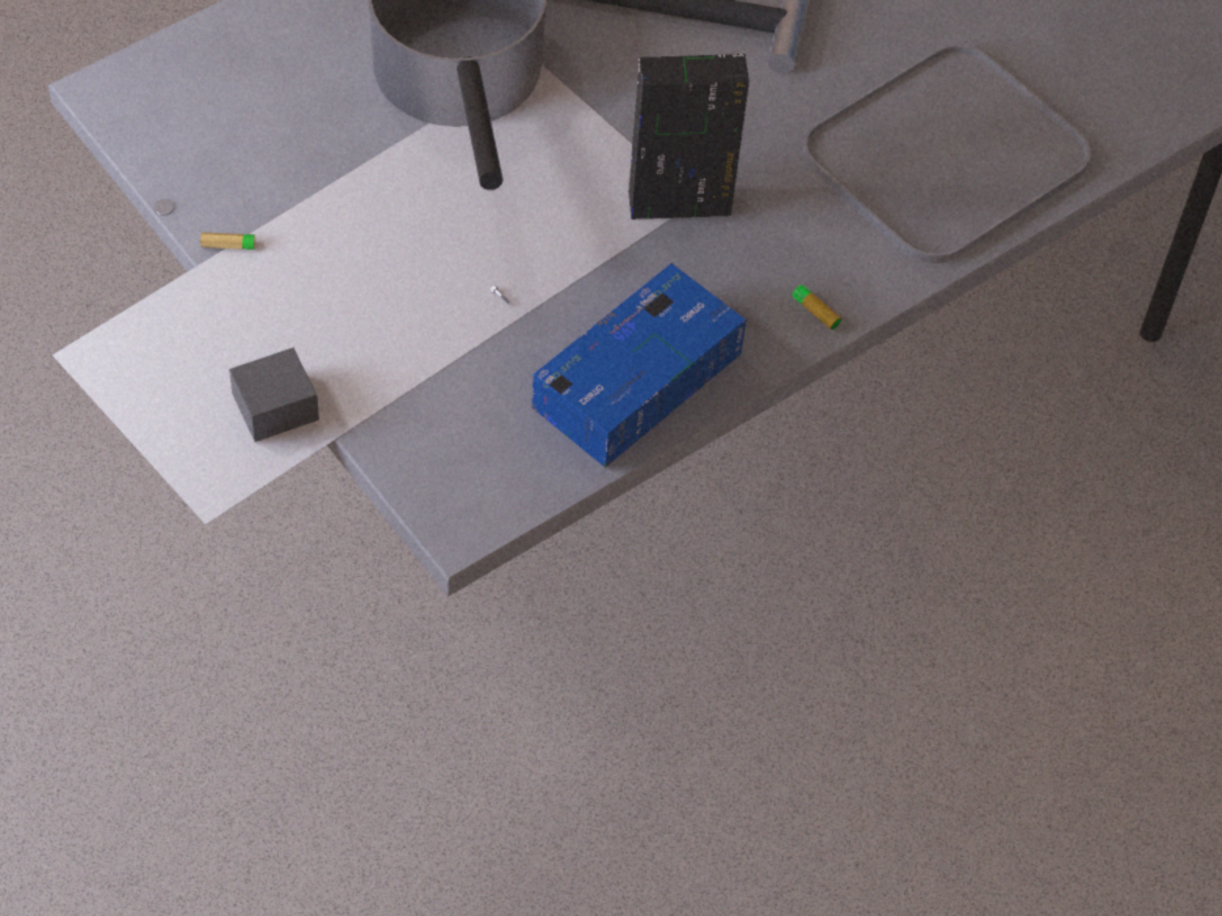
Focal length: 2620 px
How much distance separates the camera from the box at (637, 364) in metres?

~2.3 m.

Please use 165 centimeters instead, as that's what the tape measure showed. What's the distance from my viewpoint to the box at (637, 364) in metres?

1.65 m.

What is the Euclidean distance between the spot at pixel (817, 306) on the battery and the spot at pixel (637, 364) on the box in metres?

~0.14 m.

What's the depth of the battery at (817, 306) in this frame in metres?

~1.71 m.

